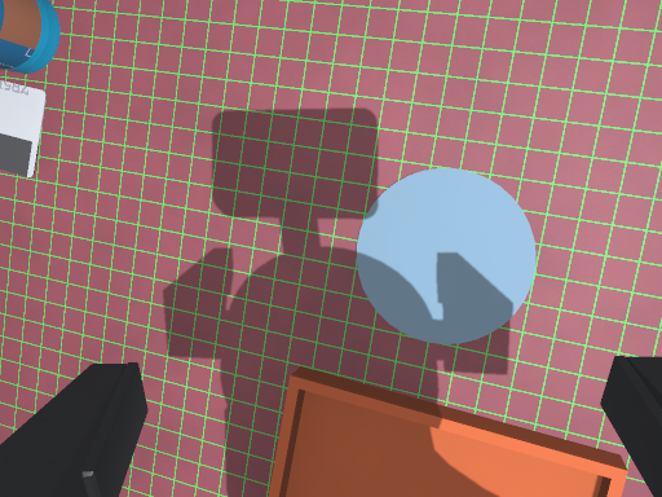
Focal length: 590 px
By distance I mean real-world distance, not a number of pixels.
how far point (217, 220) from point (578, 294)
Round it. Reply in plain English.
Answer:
Measured point to point, point (217, 220) and point (578, 294) are 19 centimetres apart.
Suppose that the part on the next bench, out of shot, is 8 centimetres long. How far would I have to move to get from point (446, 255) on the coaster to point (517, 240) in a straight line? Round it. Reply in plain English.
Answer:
From point (446, 255) on the coaster to point (517, 240) it is 4 centimetres.
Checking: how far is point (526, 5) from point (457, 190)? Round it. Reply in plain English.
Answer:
The segment joining point (526, 5) and point (457, 190) has a length of 9 centimetres.
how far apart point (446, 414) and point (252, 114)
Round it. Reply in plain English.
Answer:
Taking depth into account, point (446, 414) and point (252, 114) are 19 centimetres apart.
